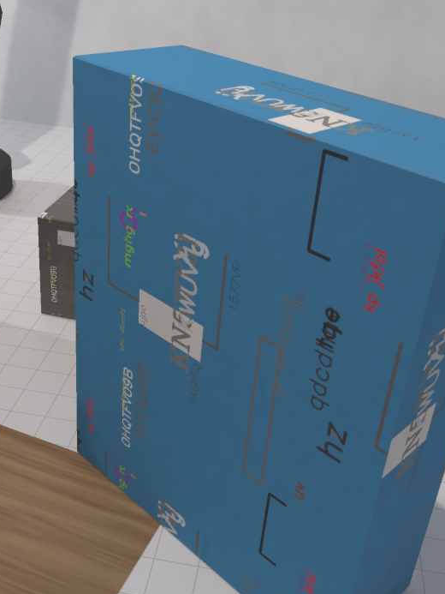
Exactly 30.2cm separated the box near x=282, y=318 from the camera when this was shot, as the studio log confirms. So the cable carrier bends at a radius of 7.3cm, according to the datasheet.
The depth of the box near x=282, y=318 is 30.2cm.
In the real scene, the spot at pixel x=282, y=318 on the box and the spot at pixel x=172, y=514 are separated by 17cm, point to point.
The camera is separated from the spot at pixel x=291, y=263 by 28.9cm.
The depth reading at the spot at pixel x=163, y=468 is 40.5cm.
